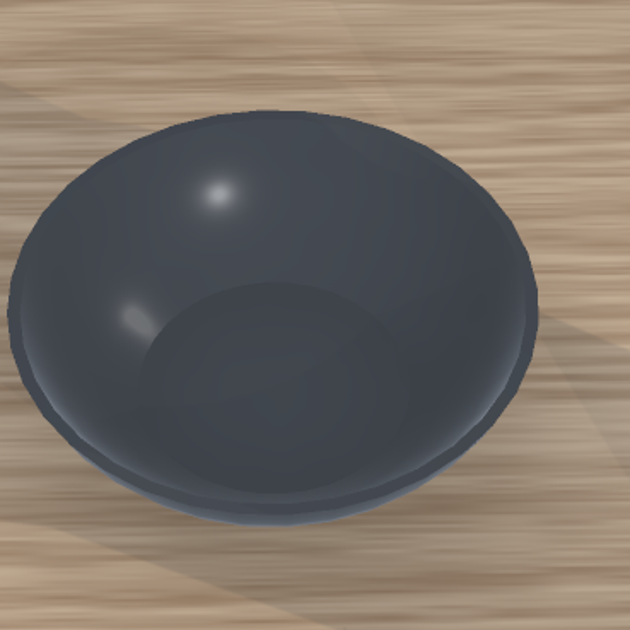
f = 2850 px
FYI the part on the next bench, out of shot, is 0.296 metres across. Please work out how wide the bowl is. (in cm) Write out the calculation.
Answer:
Distance from the camera: about 65.0 cm
Edges: (7, 319), (538, 319)
Span in pixels = 538 - 7 = 531 px
Real span = distance from the camera * span in pixels / focal length = 65.0 * 531 / 2850 = 12.1 cm
